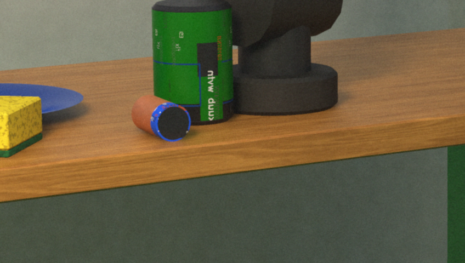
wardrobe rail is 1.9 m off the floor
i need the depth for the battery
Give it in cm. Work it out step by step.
Real size ≈ 3.2 cm
Endpoints: (154, 135), (167, 100)
Size in pixels = √((167 - 154)² + (135 - 100)²) = 37 px
Focal length ≈ 1950 px
Depth = focal length · real size / size in pixels = 1950 · 3.2 / 37 = 168.6 cm
